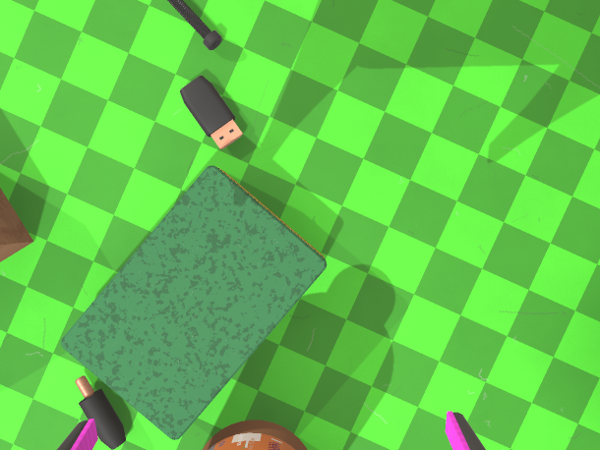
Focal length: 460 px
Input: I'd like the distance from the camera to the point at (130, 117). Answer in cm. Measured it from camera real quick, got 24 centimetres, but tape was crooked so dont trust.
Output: 24.3 centimetres.
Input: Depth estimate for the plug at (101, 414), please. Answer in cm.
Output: 23.5 centimetres.
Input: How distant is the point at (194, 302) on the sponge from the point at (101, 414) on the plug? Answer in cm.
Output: 8 centimetres.
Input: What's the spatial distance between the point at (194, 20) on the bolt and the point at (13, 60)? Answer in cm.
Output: 9.9 centimetres.
